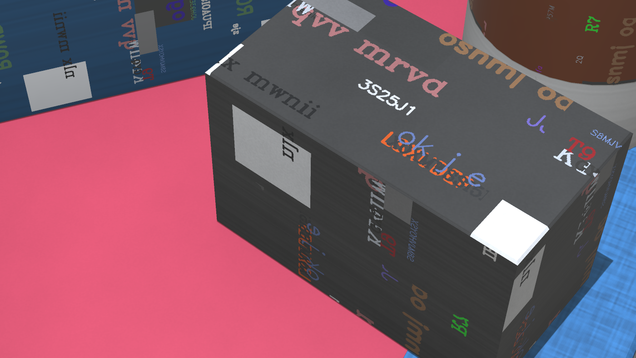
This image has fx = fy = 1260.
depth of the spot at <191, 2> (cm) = 47.6
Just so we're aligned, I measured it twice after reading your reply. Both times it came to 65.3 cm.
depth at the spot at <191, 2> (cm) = 65.3
